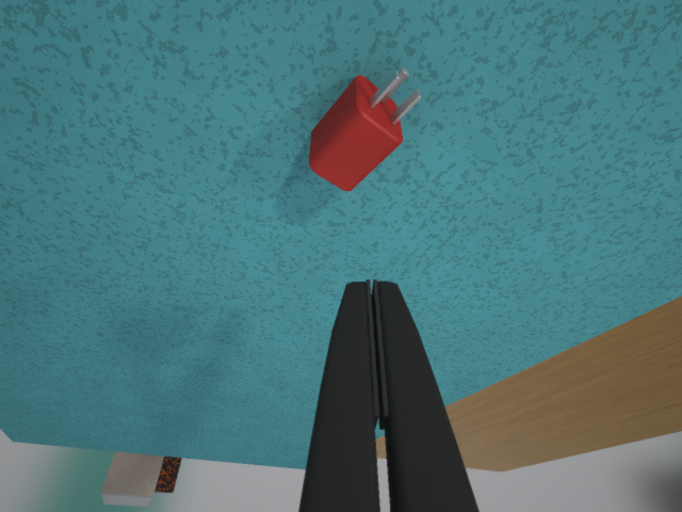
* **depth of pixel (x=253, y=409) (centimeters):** 56.5
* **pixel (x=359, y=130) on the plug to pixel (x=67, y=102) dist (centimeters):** 15
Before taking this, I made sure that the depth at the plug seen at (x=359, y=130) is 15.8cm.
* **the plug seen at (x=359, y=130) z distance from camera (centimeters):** 15.8
